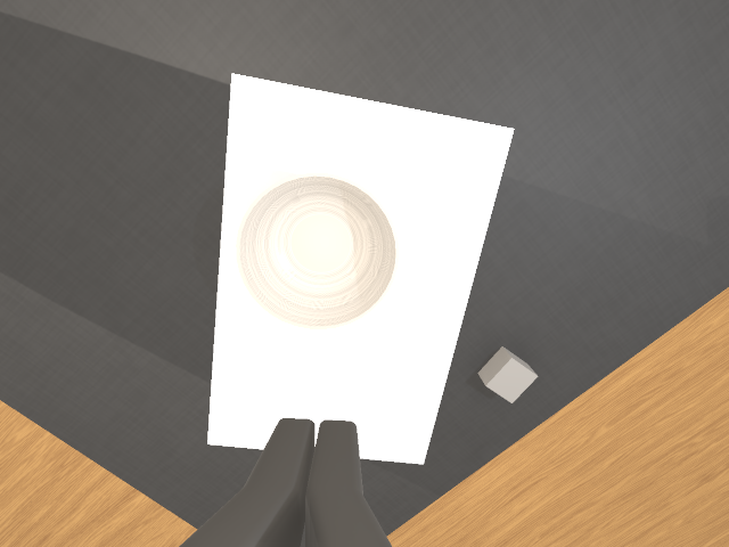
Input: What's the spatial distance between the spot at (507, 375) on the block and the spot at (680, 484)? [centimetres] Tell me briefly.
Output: Just about 190.1 cm.
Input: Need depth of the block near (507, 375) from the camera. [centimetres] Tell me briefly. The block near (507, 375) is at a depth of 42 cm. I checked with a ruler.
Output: 42 cm, going by the figure you gave.
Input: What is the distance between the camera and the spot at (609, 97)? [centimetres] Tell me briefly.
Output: 36.3 cm.
